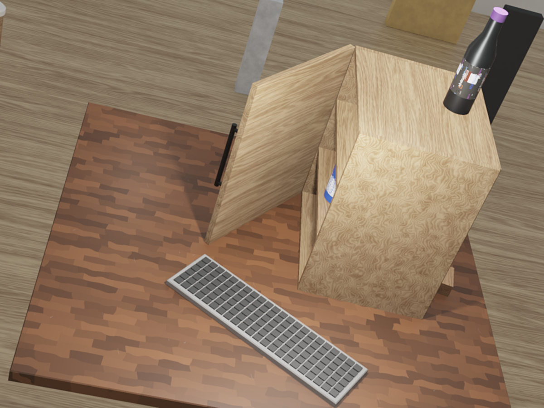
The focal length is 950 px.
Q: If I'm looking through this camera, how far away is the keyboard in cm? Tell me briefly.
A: The keyboard sits about 193 centimetres away.
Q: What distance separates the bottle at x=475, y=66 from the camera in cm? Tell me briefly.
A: Roughly 192 centimetres.
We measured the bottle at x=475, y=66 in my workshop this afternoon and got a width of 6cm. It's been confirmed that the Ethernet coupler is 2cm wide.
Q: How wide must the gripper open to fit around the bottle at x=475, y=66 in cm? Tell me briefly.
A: From what you told me, 6 centimetres.
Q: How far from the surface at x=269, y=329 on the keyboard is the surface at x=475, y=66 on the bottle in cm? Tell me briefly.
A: Straight line: 70 centimetres.
